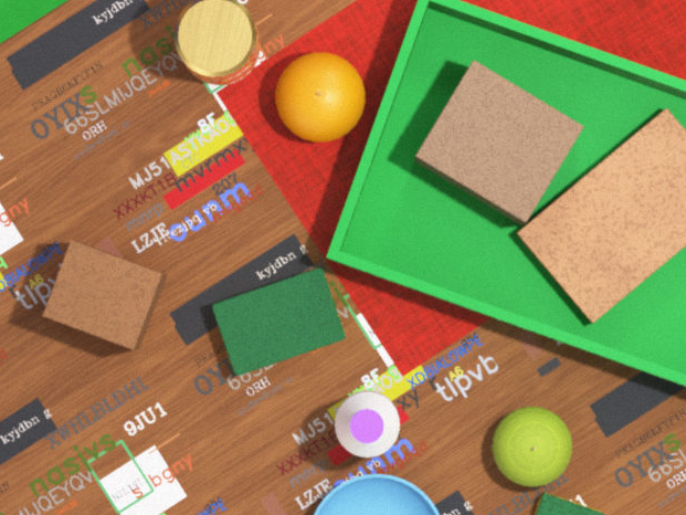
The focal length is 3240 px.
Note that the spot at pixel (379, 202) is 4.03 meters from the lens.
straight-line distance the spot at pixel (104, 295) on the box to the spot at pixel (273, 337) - 0.22 meters
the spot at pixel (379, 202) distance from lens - 4.03 meters
